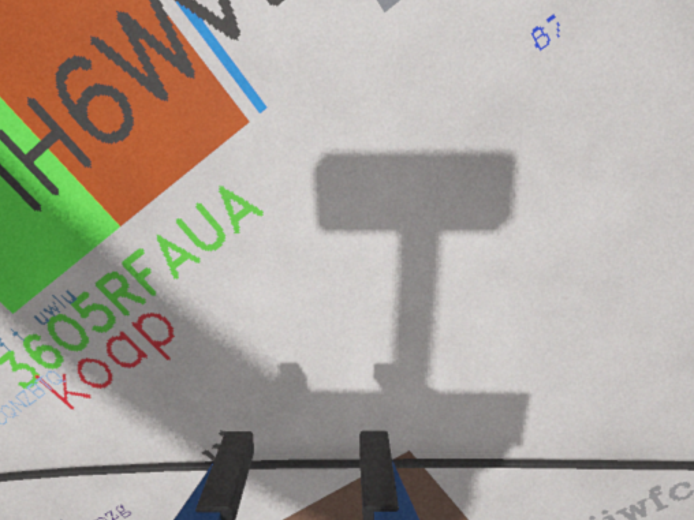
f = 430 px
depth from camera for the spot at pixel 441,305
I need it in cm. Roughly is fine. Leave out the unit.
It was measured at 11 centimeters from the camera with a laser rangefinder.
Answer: 11
